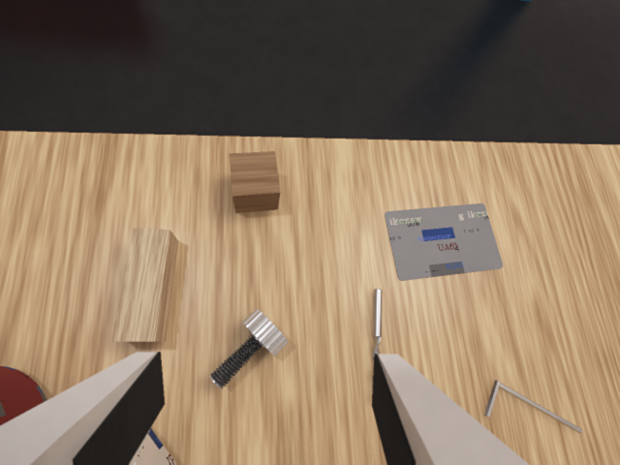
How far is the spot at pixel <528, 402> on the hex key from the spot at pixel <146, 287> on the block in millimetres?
260 mm
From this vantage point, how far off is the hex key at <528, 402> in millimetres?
238 mm
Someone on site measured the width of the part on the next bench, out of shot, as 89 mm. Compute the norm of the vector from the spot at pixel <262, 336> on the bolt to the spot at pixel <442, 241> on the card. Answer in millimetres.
154 mm
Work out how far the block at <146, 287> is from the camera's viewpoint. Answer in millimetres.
206 mm
